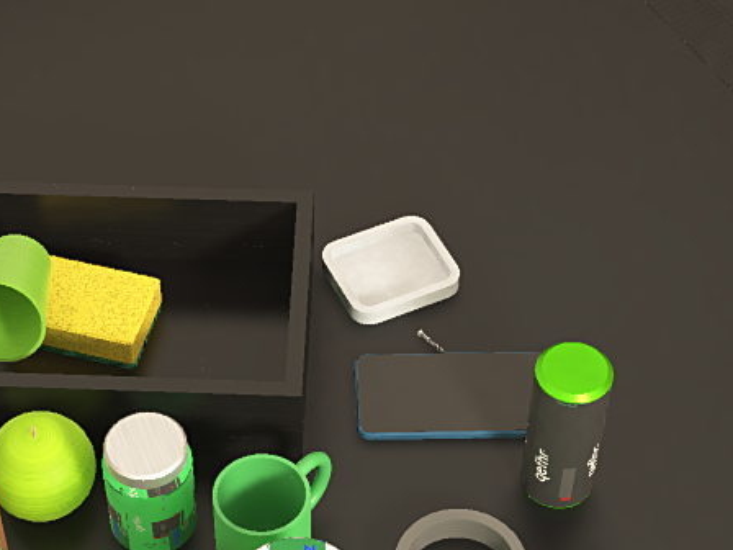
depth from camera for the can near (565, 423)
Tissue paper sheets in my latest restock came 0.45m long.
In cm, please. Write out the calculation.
Actual size ≈ 5.1 cm
Opposite edges: (528, 418), (602, 431)
Apparent size = √((602 - 528)² + (431 - 418)²) = 75 px
Focal length ≈ 1930 px
Depth = focal length × actual size / apparent size = 1930 × 5.1 / 75 = 131.2 cm
